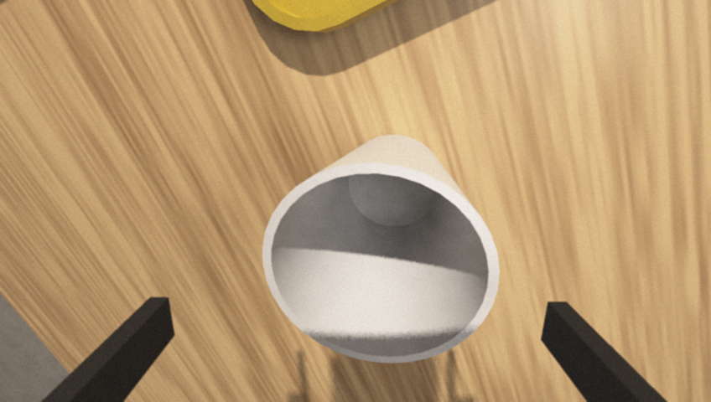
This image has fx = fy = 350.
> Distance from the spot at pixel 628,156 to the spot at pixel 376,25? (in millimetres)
Around 127 millimetres.
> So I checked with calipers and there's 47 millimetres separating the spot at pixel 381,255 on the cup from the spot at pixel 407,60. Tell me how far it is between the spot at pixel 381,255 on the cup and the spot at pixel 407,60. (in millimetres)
It comes to 47 millimetres.
